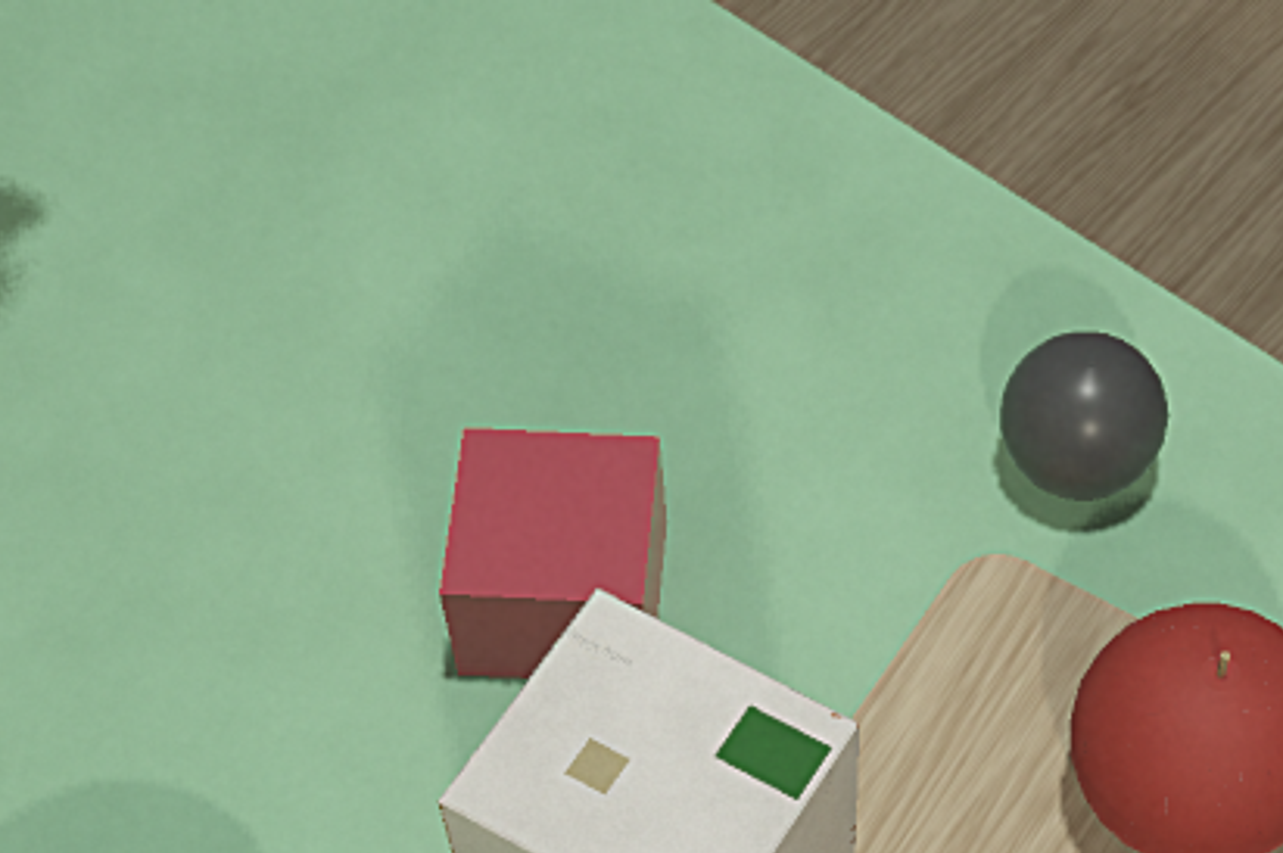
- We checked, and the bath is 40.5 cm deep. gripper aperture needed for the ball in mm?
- 52 mm
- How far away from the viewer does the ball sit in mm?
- 808 mm
